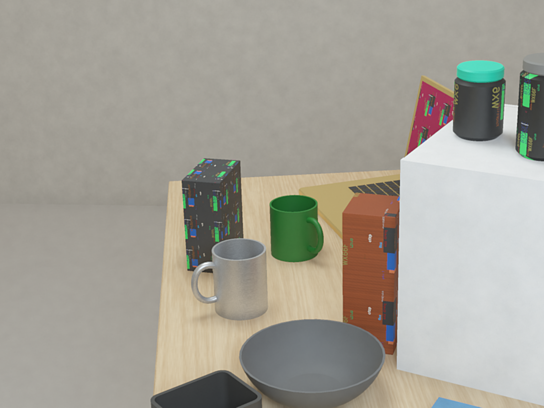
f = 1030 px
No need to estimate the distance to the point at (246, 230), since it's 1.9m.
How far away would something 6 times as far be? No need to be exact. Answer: 11.4m
